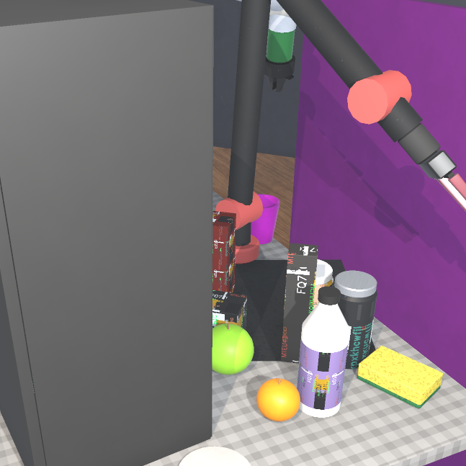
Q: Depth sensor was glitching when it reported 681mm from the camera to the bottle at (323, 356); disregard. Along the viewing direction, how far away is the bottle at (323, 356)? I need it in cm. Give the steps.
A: Physical span ≈ 6.4 cm
Edges: (300, 349), (346, 354)
Span in the image = √((346 - 300)² + (354 - 349)²) = 46 px
Focal length ≈ 660 px
Distance from the camera = focal length · physical span / span in the image = 660 · 6.4 / 46 = 91.8 cm
